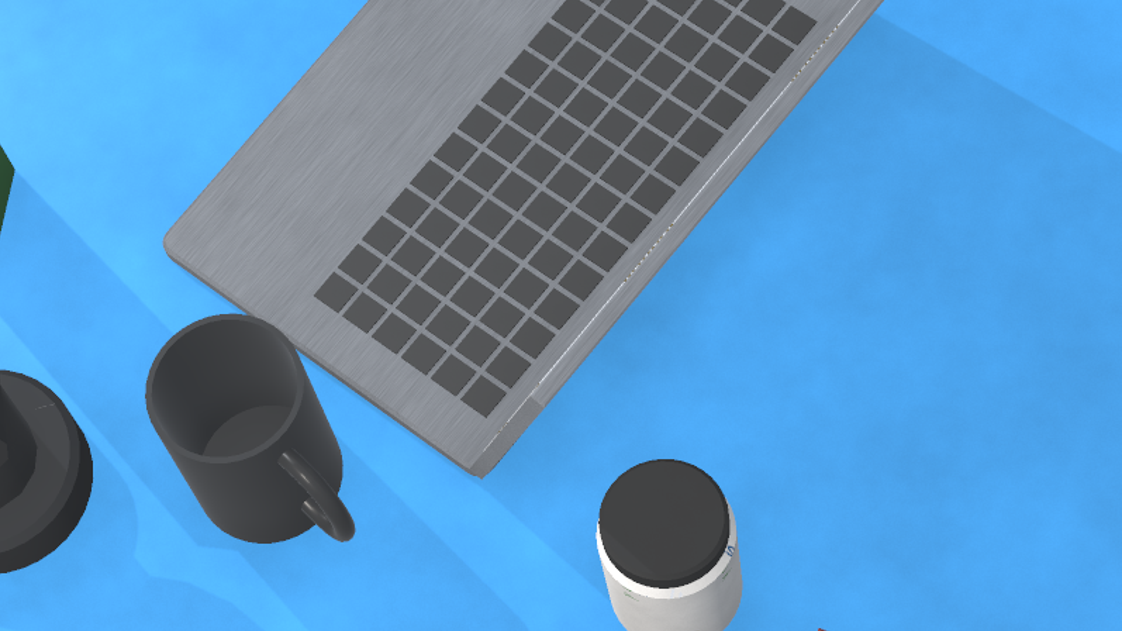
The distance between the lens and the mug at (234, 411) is 142 cm.
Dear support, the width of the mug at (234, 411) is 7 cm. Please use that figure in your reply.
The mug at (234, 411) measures 7 cm across.
